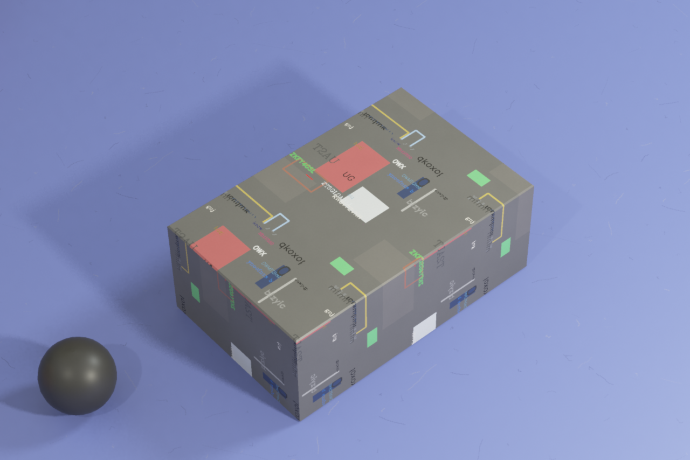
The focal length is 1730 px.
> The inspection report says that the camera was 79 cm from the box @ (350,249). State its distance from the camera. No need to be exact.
79 cm from the camera.
